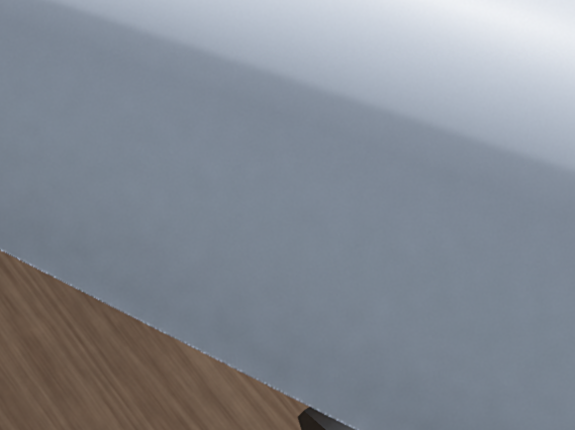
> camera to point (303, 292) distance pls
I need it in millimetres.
163
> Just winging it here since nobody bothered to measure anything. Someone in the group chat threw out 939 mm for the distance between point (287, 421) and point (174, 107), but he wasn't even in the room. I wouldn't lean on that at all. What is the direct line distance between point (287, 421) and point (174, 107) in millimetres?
392
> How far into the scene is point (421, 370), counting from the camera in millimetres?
154
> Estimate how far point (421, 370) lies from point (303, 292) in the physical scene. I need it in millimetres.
18
